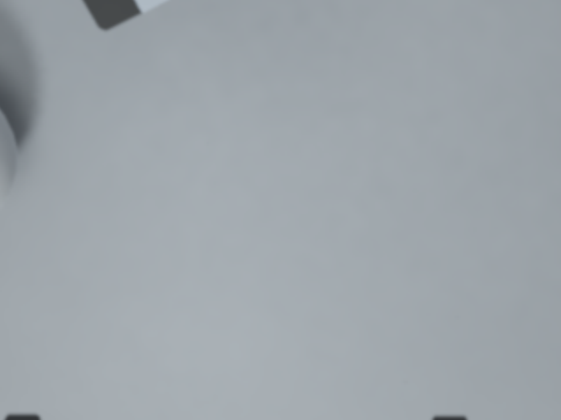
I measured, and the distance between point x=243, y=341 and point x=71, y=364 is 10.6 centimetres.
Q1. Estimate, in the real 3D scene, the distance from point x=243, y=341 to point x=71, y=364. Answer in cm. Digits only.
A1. 10.6

